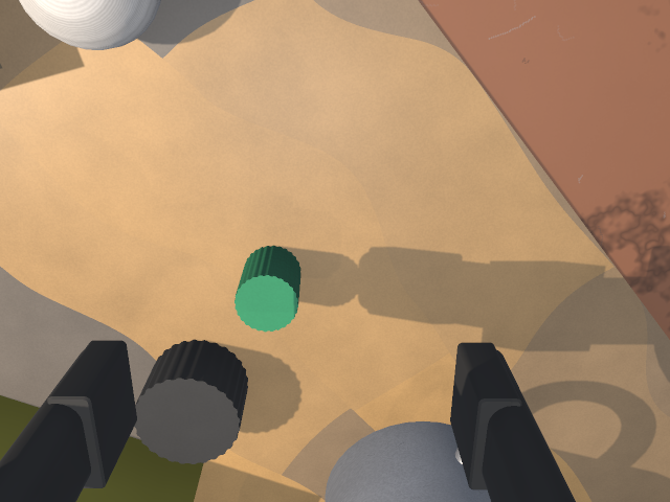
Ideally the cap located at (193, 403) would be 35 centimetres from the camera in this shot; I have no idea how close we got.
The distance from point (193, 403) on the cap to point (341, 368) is 7 centimetres.
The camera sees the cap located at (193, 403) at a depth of 23 centimetres.
